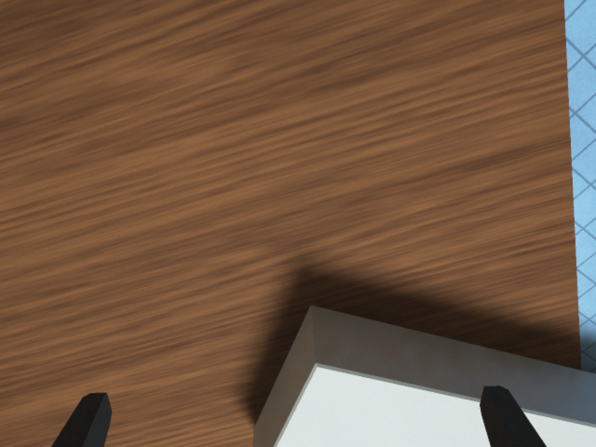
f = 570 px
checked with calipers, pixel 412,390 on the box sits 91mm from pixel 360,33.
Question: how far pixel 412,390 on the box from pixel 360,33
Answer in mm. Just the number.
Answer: 91

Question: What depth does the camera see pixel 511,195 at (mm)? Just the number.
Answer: 146

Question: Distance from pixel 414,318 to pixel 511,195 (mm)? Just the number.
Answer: 46

